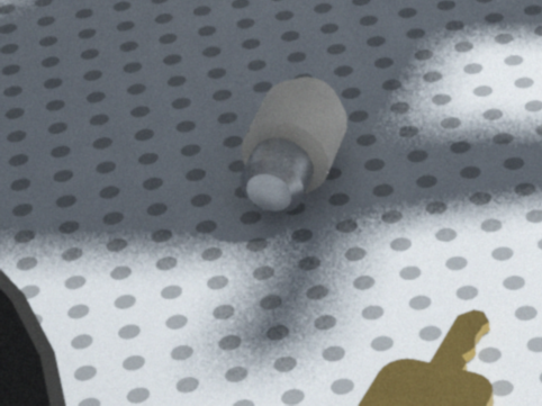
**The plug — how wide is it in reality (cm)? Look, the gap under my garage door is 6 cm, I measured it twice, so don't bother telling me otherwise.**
2.2 cm wide.

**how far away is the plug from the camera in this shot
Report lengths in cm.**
That's 50.2 cm.

